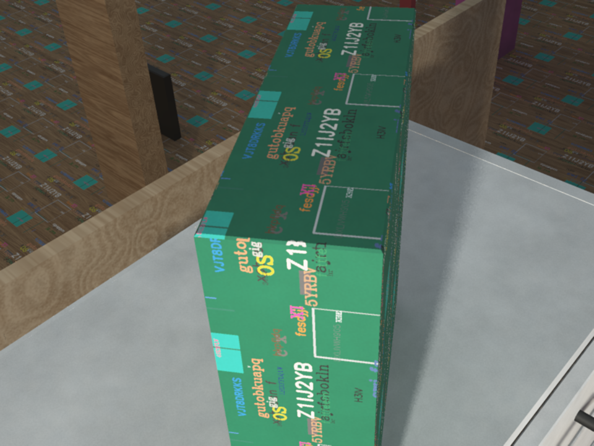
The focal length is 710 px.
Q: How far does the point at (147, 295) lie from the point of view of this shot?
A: It's 46.8 cm away.
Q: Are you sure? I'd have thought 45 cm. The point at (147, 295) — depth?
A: It's 46.8 cm away.
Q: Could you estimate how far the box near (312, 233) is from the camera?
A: 21.1 cm.
